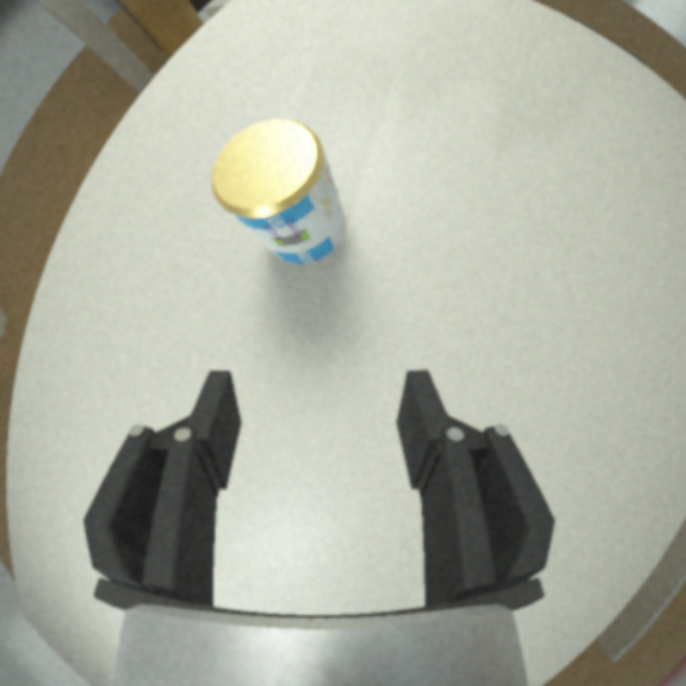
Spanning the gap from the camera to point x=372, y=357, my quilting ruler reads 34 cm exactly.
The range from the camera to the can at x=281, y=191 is 21 cm.
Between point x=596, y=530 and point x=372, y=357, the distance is 40 cm.
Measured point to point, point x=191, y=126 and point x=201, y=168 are 10 cm apart.
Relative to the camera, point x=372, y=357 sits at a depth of 34 cm.
